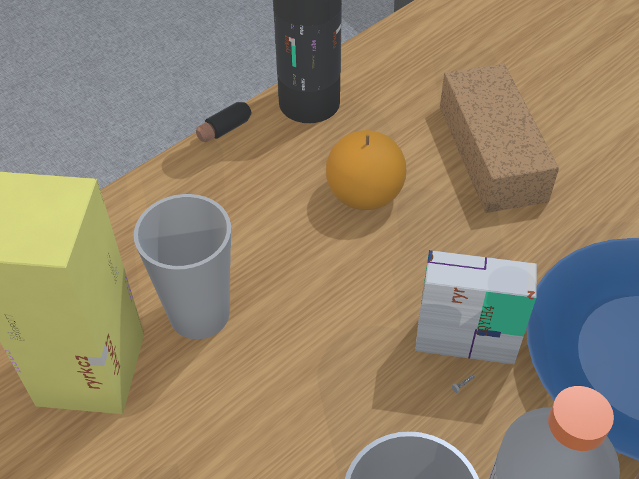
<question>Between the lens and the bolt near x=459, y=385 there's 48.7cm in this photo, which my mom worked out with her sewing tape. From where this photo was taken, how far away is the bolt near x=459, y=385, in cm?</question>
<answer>48.7cm from the camera.</answer>
